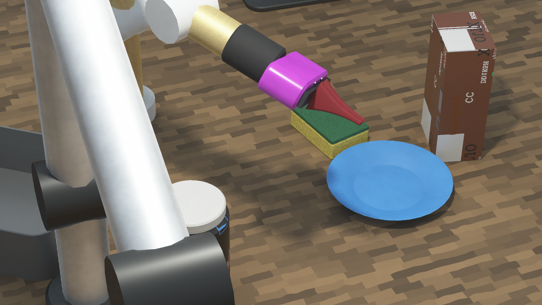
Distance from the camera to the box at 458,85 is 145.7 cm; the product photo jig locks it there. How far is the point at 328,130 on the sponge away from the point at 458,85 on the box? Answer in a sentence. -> A straight line from the point at 328,130 on the sponge to the point at 458,85 on the box would be 17 cm long.
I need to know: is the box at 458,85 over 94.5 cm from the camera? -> Yes.
